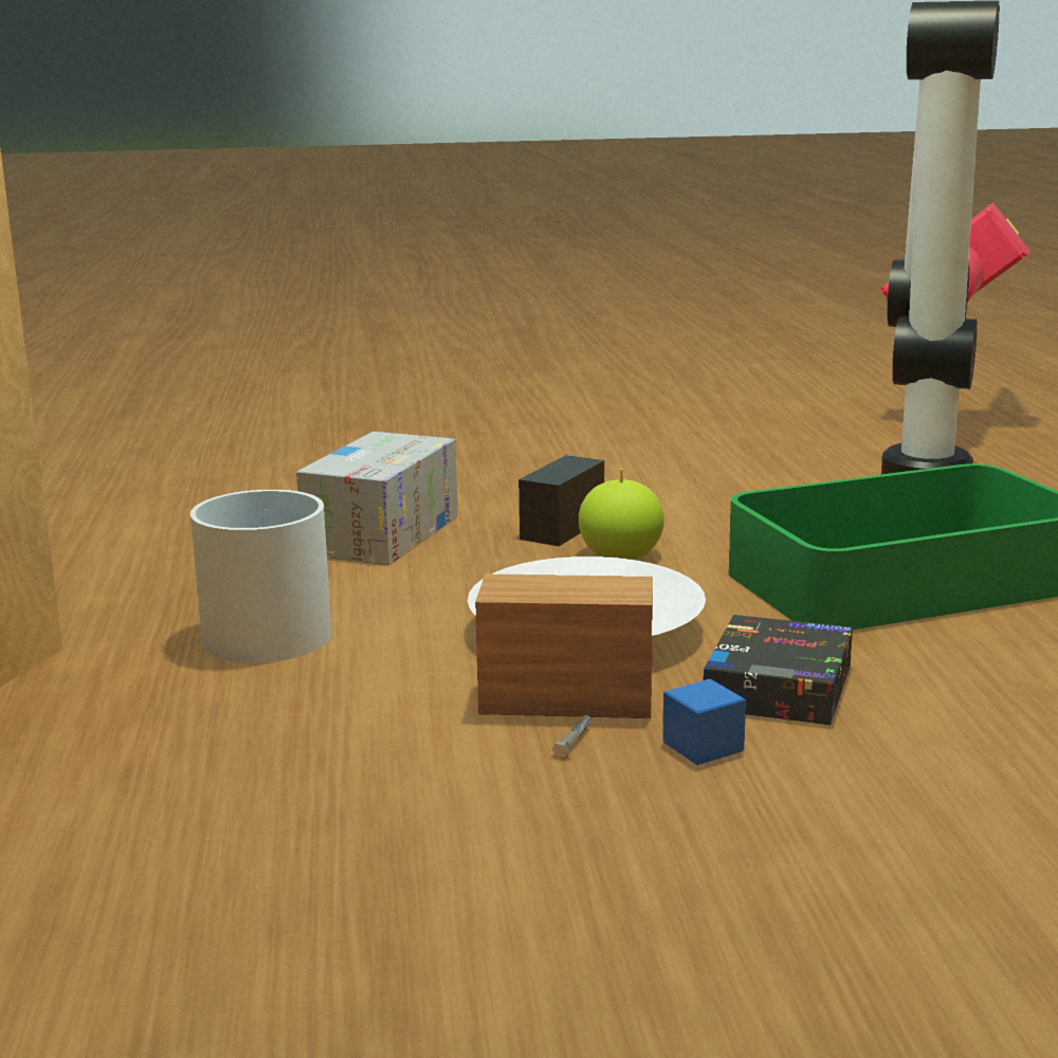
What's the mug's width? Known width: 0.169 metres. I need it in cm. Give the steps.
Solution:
Real size ≈ 16.9 cm (your figure)
Answer: 16.9 cm
